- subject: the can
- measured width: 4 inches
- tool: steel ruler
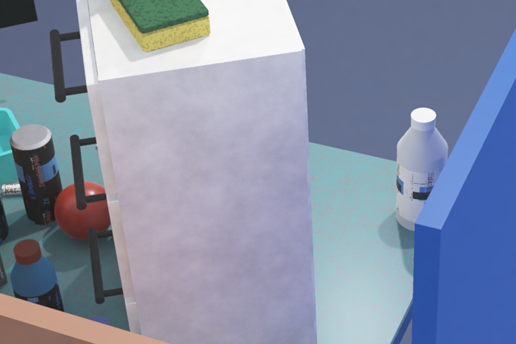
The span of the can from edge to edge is 4 inches.
